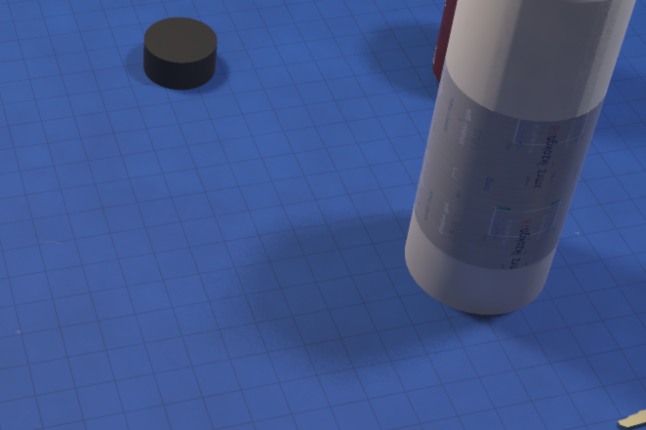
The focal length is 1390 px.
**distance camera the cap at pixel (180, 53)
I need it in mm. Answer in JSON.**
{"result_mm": 965}

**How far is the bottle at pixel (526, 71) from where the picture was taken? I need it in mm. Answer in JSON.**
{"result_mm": 709}

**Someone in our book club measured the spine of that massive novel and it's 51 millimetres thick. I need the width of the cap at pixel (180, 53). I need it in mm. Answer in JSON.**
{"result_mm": 50}

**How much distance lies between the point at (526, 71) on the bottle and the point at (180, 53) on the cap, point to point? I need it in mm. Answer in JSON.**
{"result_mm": 314}

